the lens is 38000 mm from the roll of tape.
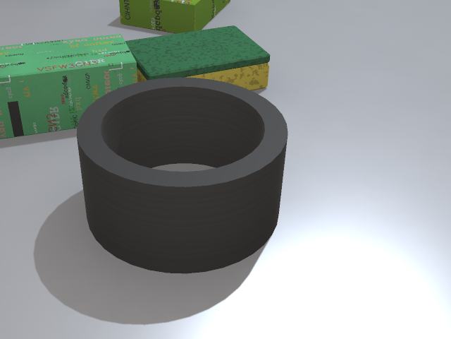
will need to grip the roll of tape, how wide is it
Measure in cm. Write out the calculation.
38000 mm can't be right, so I'll go by the picture.
Distance from the camera ≈ 27.2 cm
Edges: (82, 175), (282, 175)
Size in pixels = 282 - 82 = 200 px
Focal length ≈ 600 px
Real size = distance from the camera · size in pixels / focal length = 27.2 · 200 / 600 = 9.1 cm
